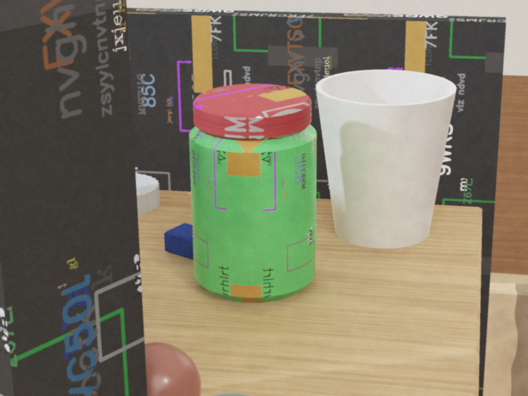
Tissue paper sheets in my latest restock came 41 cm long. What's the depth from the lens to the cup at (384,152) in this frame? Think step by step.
Physical size ≈ 7.1 cm
Opposite edges: (325, 159), (442, 159)
Size in the image = 442 - 325 = 117 px
Focal length ≈ 1150 px
Distance = focal length * physical size / size in the image = 1150 * 7.1 / 117 = 69.8 cm
